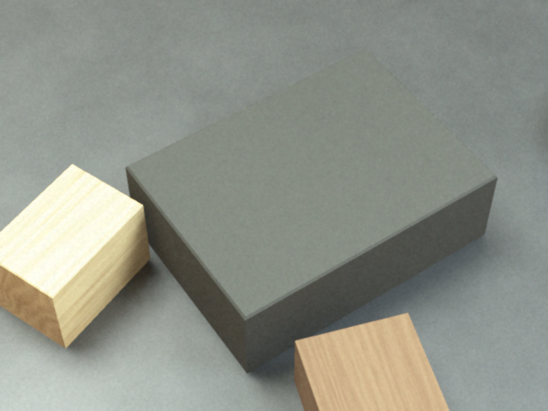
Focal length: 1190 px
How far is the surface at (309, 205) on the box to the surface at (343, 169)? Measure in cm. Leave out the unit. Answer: 2.1
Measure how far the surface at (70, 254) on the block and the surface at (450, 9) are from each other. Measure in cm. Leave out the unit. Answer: 22.2
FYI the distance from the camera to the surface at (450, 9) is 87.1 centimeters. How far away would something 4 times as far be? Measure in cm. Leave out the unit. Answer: 348.4
